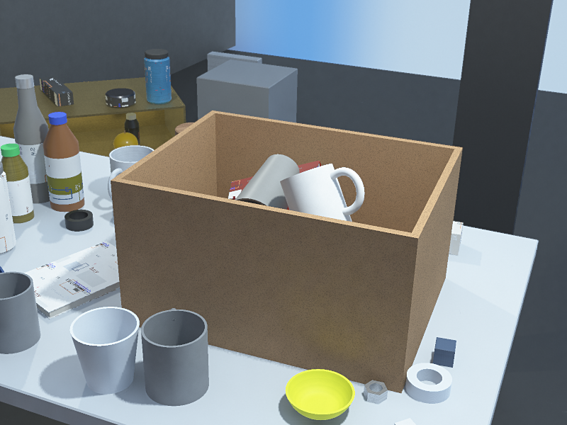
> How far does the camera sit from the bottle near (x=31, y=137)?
1.376 m
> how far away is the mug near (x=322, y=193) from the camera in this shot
0.958 m
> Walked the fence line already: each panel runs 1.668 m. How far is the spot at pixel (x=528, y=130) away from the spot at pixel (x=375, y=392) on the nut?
1.372 m
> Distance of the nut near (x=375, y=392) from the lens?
0.951 m
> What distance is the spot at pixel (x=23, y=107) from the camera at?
1.365 m
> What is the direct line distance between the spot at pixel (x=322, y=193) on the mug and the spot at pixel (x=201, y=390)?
0.284 m
